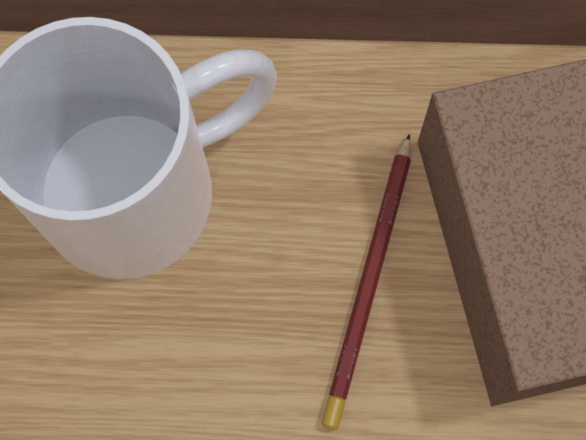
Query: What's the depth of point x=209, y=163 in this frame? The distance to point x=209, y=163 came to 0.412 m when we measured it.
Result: 0.412 m
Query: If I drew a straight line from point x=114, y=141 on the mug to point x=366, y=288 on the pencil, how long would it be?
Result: 0.115 m
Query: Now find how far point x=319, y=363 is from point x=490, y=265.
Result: 0.081 m
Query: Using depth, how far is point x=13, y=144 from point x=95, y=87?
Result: 0.039 m
